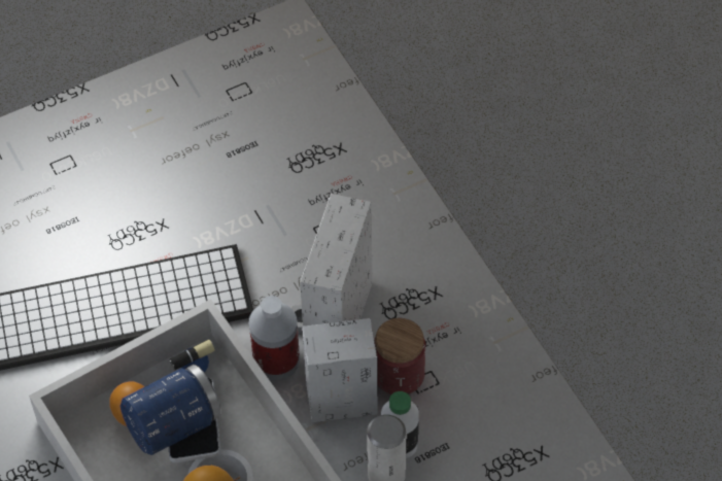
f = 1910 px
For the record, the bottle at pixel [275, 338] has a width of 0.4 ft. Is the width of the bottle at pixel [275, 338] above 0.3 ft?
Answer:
Yes
